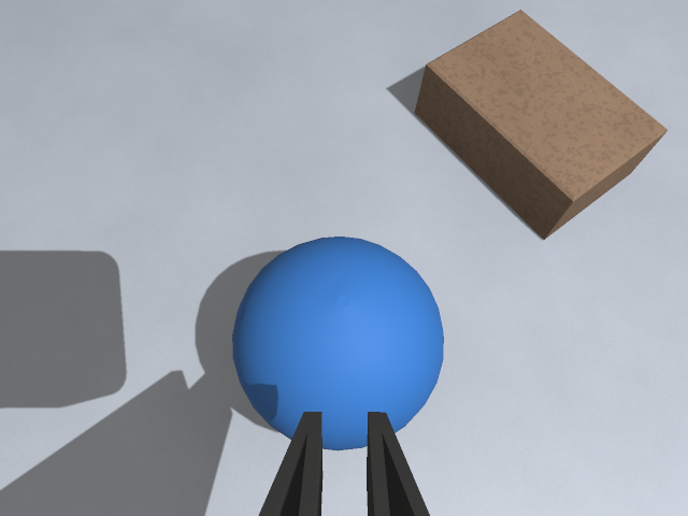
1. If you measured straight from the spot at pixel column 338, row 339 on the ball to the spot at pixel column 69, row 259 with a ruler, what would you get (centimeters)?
11.4cm
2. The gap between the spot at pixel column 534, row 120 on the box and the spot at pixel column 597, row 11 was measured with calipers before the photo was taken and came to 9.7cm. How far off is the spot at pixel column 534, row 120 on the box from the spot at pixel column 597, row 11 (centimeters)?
9.7cm
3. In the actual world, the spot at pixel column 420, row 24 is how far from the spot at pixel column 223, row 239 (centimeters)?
12.2cm
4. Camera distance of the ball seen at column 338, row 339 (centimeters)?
11.9cm
